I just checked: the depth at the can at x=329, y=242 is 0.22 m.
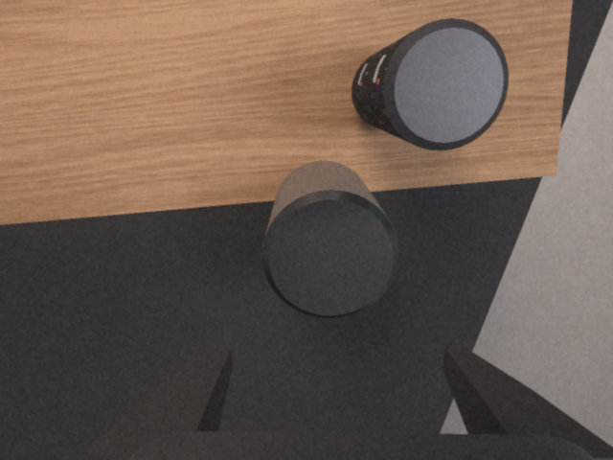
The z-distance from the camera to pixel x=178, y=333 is 0.36 m.
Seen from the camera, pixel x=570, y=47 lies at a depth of 0.29 m.
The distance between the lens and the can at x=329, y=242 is 0.22 m.
